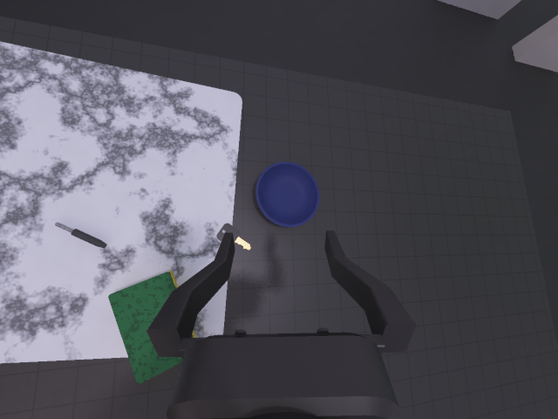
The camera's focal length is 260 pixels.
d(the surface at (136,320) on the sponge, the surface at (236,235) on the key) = 13 cm.
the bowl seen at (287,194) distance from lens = 34 cm.
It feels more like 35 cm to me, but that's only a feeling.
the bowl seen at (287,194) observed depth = 34 cm.
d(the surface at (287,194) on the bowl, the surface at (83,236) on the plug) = 23 cm.
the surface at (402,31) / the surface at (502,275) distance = 148 cm.
